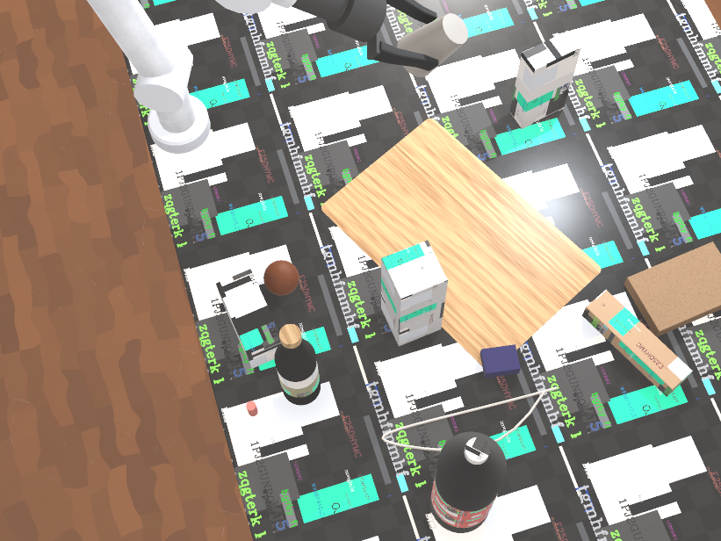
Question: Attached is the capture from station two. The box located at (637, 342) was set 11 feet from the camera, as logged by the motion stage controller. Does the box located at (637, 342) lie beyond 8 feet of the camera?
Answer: Yes

